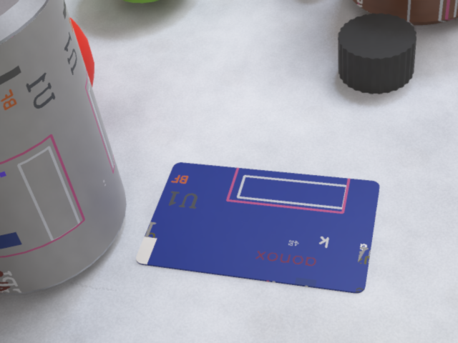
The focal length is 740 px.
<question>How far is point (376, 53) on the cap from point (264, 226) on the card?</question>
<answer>approximately 0.095 m</answer>
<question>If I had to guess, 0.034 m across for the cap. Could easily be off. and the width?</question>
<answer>approximately 0.033 m</answer>
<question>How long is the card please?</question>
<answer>approximately 0.086 m</answer>
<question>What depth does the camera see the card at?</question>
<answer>approximately 0.284 m</answer>
